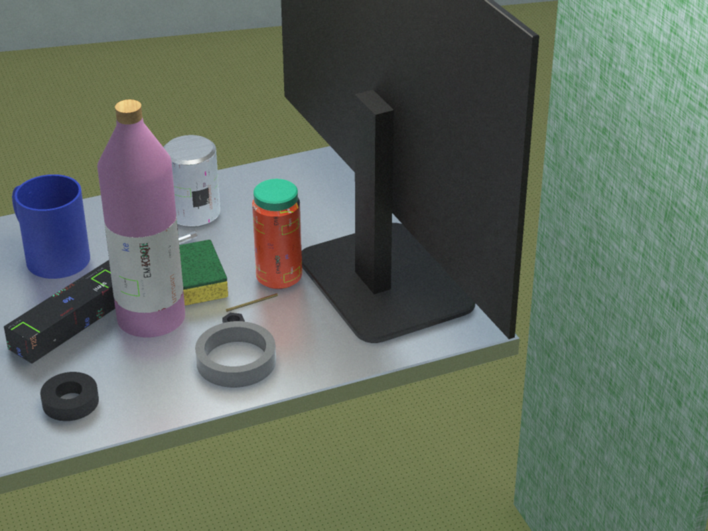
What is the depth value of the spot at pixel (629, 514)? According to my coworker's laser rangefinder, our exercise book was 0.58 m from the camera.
about 2.4 m
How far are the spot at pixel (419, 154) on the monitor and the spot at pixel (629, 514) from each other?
about 0.96 m
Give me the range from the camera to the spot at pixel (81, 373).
about 1.75 m
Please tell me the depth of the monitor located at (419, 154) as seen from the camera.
about 1.71 m
